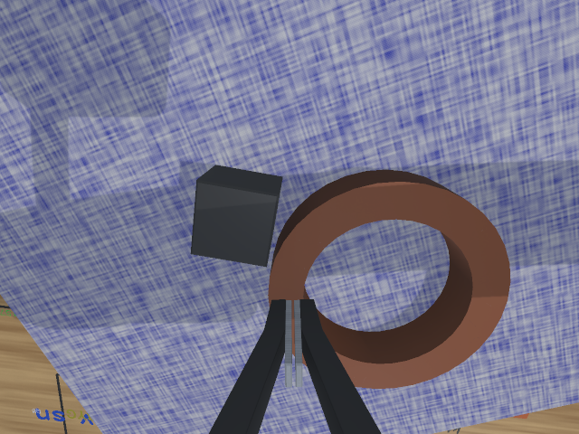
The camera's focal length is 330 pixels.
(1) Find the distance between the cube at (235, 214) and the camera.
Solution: 130 millimetres
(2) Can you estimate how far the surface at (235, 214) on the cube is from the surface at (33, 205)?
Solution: 113 millimetres
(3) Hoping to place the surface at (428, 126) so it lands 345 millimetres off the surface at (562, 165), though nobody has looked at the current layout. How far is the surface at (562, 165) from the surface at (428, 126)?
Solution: 66 millimetres
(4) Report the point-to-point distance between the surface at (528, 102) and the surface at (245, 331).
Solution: 178 millimetres
